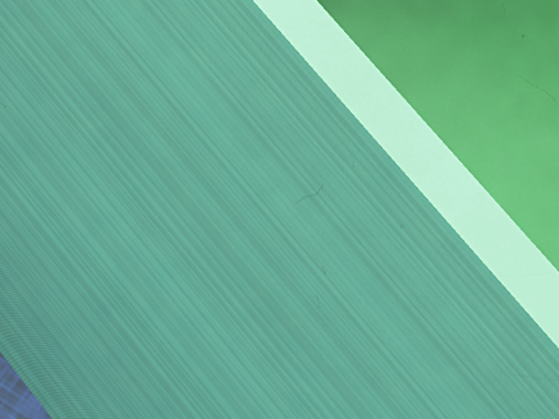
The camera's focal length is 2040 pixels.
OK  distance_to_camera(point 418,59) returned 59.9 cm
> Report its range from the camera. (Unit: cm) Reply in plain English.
That's 59.9 cm.
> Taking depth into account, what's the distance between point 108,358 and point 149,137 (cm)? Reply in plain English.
10.4 cm
